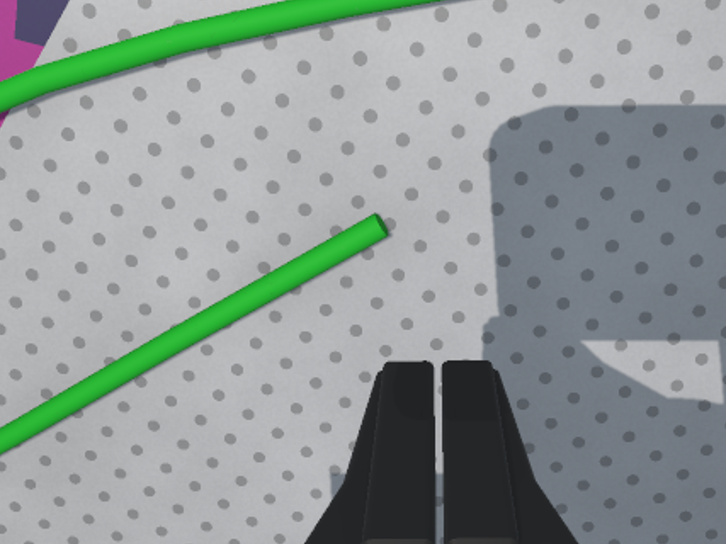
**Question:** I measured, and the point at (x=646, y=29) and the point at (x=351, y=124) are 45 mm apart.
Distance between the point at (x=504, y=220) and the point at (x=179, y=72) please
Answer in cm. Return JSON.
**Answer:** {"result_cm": 5.4}

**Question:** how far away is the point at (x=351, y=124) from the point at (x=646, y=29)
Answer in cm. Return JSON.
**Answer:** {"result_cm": 4.5}

